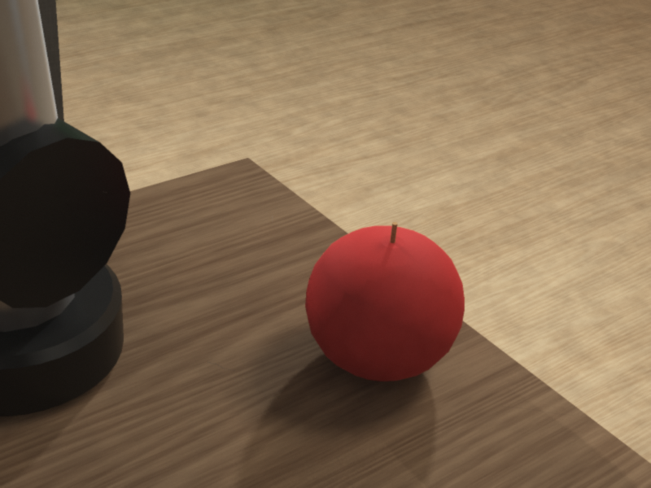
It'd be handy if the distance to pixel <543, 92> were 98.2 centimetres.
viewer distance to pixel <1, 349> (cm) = 46.6
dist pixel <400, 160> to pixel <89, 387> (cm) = 197.5
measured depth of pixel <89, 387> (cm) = 49.3
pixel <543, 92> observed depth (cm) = 280.4
